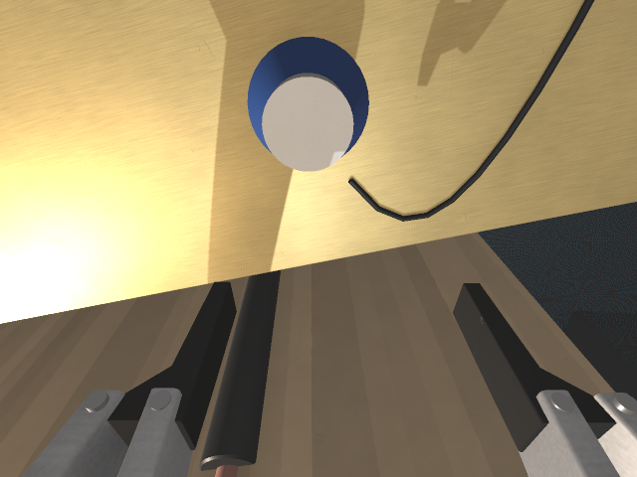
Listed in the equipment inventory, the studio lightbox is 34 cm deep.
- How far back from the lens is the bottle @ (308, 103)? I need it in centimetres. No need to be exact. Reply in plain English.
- Depth: 10 cm.
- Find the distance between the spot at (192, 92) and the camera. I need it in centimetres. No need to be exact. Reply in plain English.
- That's 19 cm.
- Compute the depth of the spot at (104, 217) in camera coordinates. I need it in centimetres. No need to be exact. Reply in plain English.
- Maybe 24 cm.
